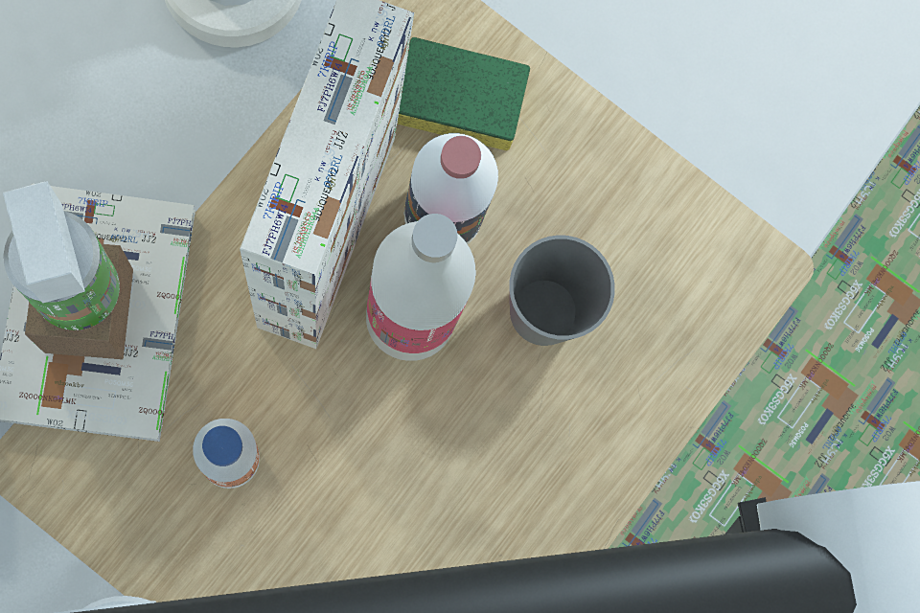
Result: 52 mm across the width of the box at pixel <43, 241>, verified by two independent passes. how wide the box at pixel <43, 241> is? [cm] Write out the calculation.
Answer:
Real span = 5.2 cm (your figure)
Answer: 5.2 cm
